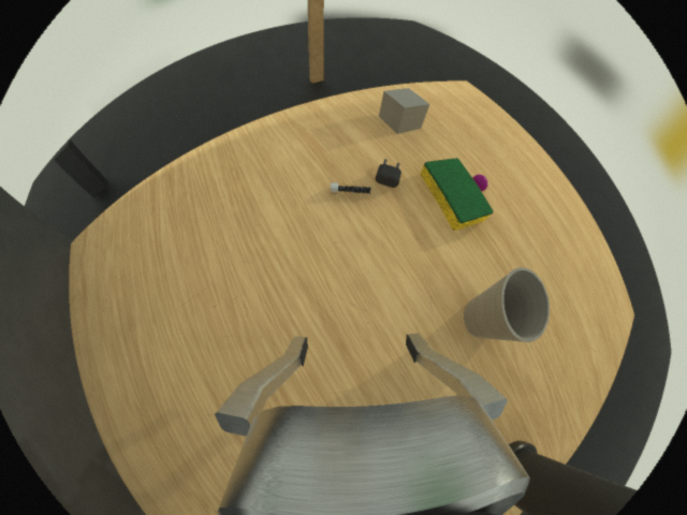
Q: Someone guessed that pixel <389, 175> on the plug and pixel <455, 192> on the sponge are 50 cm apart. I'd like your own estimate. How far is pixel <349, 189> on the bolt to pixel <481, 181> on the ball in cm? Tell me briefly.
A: Around 20 cm, point to point.
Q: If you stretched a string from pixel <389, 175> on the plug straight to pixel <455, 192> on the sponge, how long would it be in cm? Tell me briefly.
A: About 9 cm.
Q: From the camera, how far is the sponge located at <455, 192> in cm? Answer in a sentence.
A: I'd say 28 cm.
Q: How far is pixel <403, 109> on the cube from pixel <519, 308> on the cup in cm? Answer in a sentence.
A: They're about 32 cm apart.
